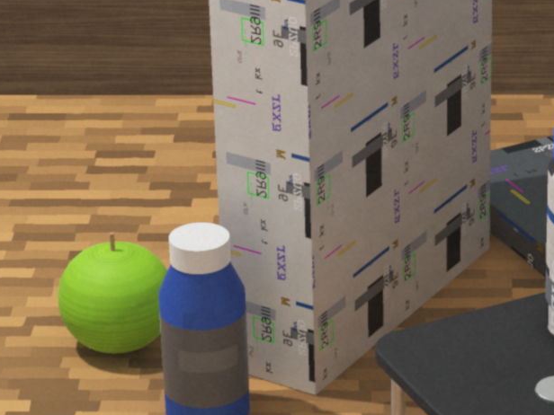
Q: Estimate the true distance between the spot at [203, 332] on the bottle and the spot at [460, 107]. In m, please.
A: The 3D distance between the spot at [203, 332] on the bottle and the spot at [460, 107] comes to 0.22 metres.
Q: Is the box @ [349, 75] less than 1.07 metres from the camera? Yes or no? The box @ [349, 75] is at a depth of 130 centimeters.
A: no
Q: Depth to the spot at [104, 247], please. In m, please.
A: The camera is separated from the spot at [104, 247] by 1.38 metres.
